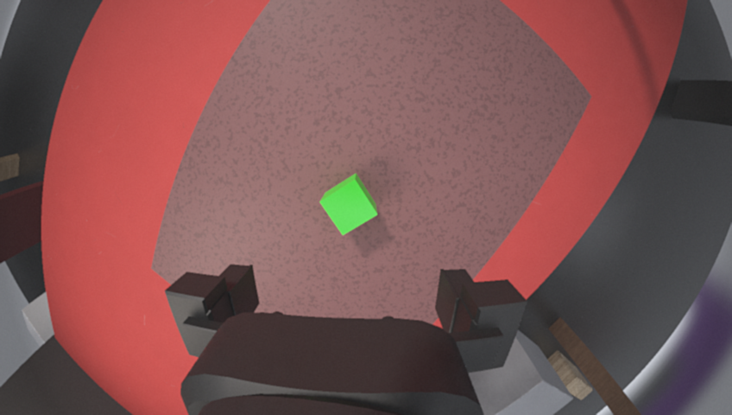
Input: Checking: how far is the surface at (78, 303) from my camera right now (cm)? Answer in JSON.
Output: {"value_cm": 31.5}
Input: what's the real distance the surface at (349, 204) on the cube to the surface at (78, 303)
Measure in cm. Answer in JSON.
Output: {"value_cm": 64.7}
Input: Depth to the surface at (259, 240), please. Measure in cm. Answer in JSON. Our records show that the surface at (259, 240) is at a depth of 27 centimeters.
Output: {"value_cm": 27}
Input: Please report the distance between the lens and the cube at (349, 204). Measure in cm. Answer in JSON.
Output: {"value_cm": 22.4}
